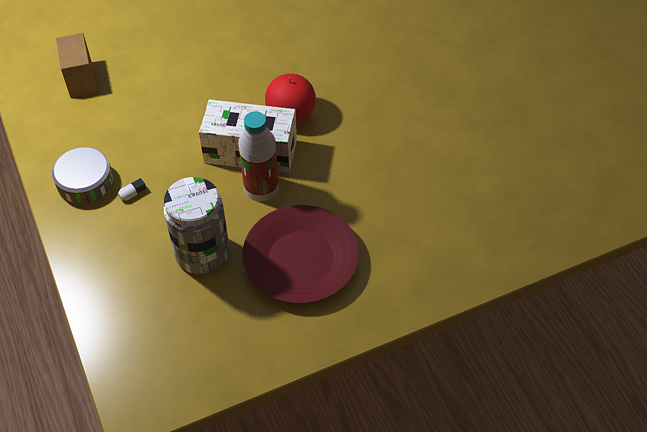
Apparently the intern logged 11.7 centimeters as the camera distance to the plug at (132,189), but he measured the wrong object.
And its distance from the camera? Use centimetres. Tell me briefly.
The plug at (132,189) sits about 135.9 centimeters away.
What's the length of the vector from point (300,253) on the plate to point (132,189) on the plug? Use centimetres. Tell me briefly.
That's roughly 27.1 centimeters.
